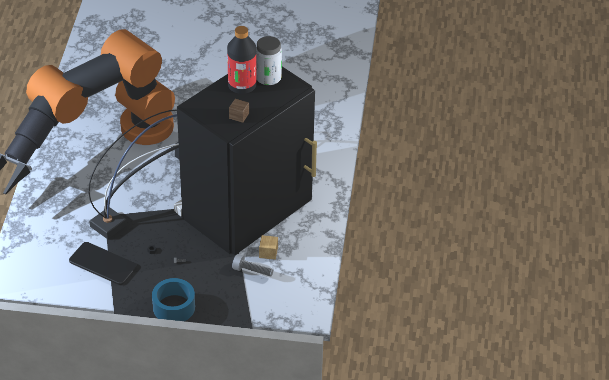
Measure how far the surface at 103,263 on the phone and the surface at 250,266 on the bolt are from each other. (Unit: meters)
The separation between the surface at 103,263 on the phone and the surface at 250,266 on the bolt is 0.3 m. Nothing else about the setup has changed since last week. That's given as 0.3 m.
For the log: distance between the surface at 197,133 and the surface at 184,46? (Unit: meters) 0.66 m
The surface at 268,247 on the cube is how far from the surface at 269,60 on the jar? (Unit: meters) 0.39 m
